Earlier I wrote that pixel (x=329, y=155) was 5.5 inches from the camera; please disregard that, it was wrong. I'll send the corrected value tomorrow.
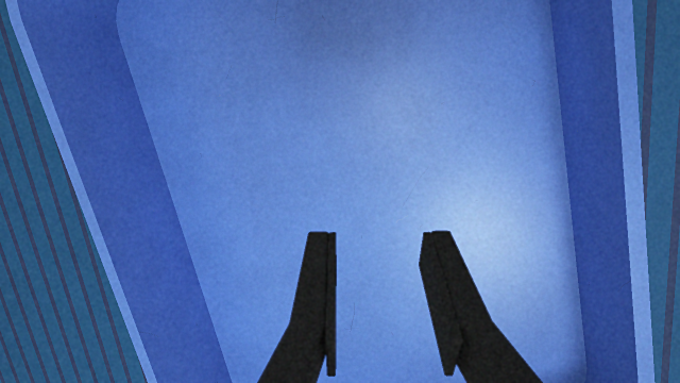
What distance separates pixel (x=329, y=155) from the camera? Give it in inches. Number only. 8.7
